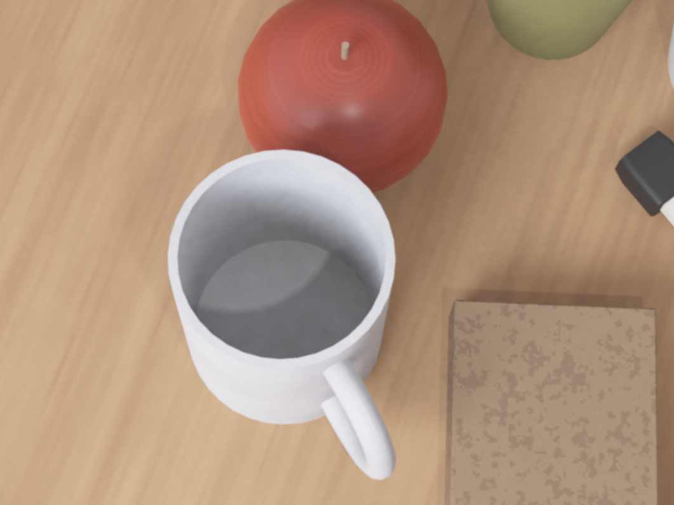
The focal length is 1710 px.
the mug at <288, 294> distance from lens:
65 centimeters
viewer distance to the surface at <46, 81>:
67 centimeters
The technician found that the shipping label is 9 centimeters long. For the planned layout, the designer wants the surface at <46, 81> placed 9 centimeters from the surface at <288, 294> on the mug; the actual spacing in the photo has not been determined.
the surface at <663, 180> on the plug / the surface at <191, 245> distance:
19 centimeters
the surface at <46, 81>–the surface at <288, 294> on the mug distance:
13 centimeters
